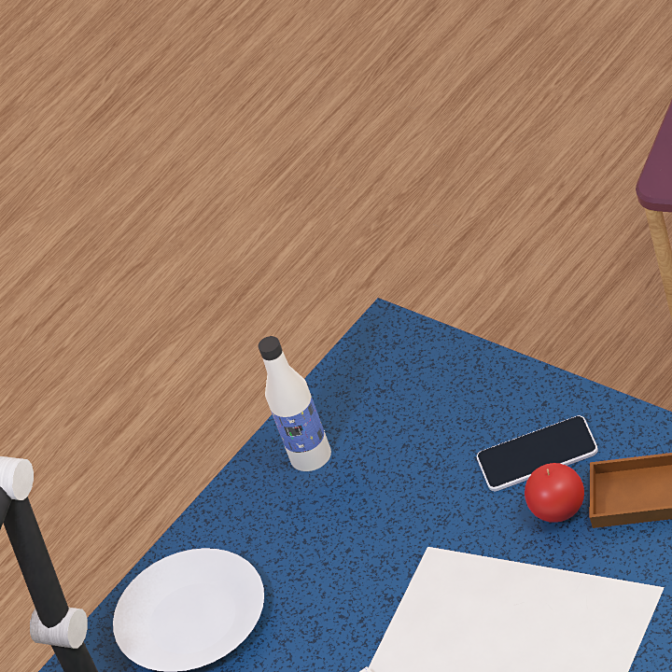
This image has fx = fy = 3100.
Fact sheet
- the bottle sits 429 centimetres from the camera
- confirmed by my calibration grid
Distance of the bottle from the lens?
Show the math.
Distance: about 429.0 cm, as given
There's nothing to calculate: the depth is 429.0 cm.
